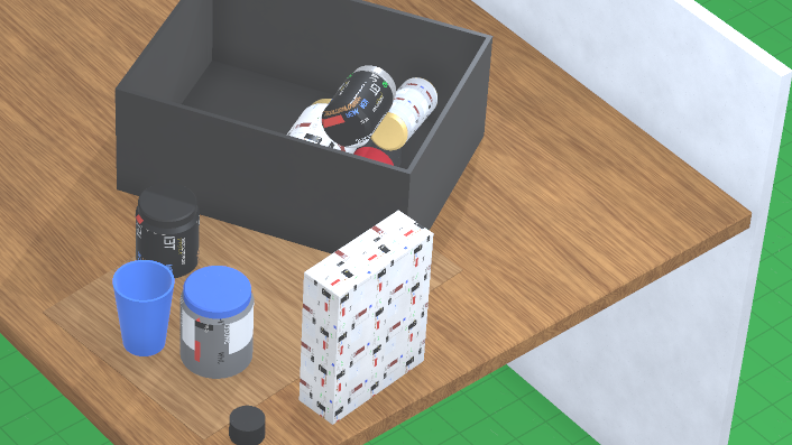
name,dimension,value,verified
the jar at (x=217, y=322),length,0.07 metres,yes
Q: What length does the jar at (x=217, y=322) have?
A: You said it's 0.07 metres.
